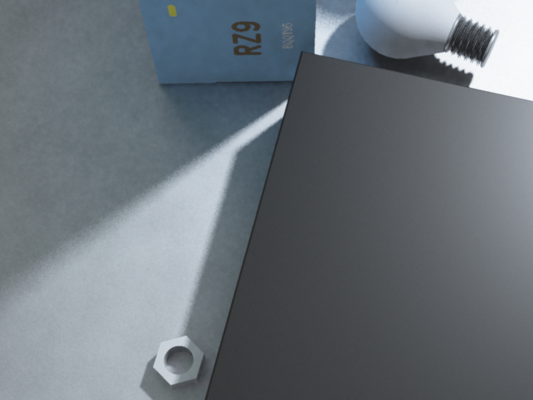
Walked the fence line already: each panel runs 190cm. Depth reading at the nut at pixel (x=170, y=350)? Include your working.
True size ≈ 2.0 cm
Edges: (160, 343), (198, 381)
Size in the image = sqrt((198 - 160)^2 + (381 - 343)^2) = 54 px
Focal length ≈ 1060 px
Depth = focal length * true size / size in the image = 1060 * 2.0 / 54 = 39.3 cm
